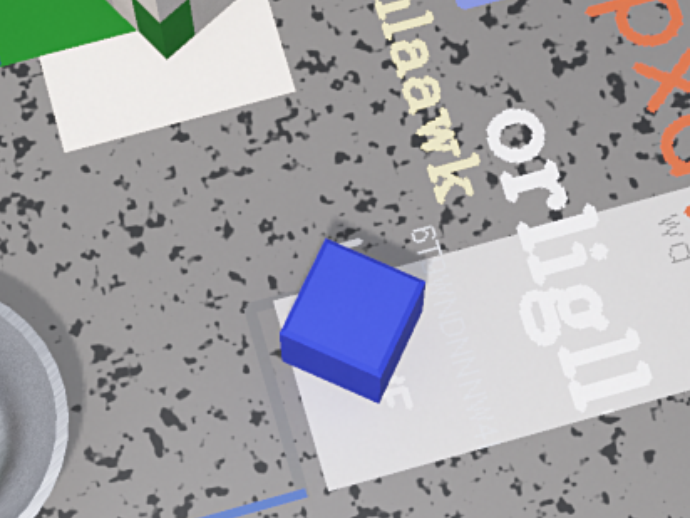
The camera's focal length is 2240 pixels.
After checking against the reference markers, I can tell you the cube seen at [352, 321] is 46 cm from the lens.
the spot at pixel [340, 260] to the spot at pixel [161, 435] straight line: 5 cm
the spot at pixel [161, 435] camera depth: 48 cm
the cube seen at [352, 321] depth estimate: 46 cm
